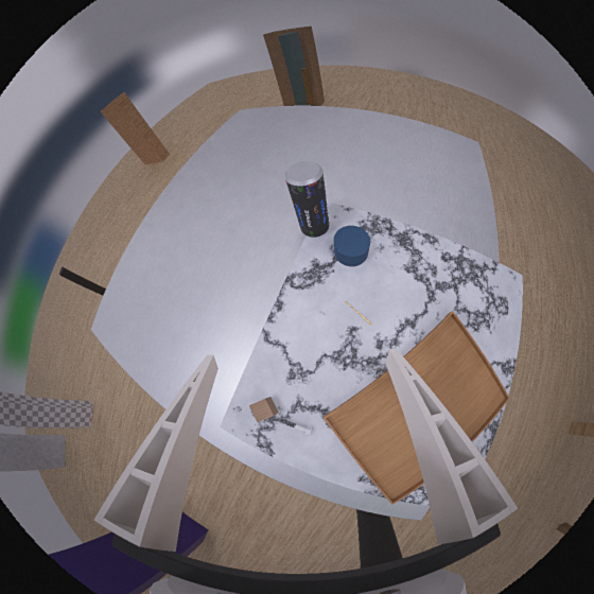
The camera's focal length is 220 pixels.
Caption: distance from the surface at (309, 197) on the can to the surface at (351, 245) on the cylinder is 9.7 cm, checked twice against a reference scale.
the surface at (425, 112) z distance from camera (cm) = 152.8
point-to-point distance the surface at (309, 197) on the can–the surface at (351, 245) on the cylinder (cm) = 9.7
